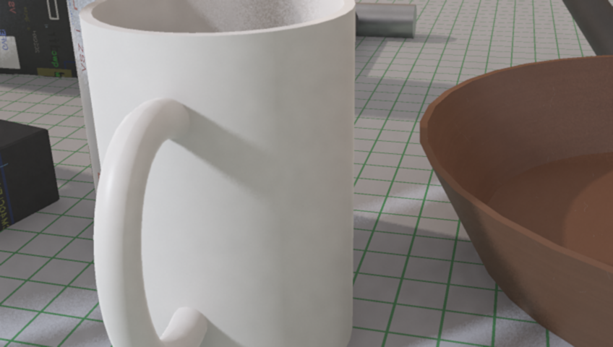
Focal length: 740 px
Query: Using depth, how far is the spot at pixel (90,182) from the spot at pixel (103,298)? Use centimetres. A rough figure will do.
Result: 20 cm.
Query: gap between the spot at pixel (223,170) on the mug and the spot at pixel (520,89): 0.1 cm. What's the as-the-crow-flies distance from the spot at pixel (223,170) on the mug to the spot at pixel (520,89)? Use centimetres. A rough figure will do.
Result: 0.1 cm can't be right. It looks like about 21 cm.
